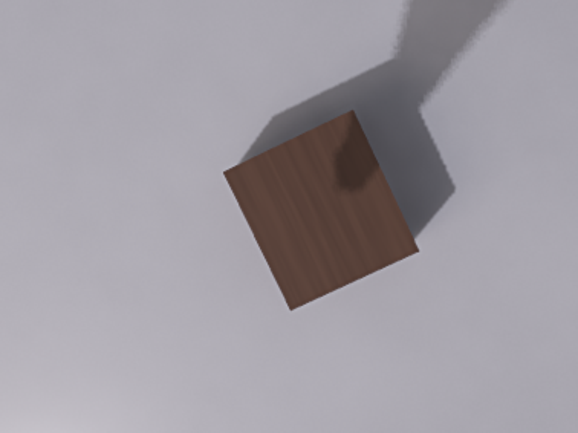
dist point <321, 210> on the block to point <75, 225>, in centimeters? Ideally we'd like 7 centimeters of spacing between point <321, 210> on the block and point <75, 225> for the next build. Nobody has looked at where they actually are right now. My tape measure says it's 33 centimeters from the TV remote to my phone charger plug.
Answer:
That's roughly 8.9 cm.
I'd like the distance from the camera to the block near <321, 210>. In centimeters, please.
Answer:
22.5 cm or so.
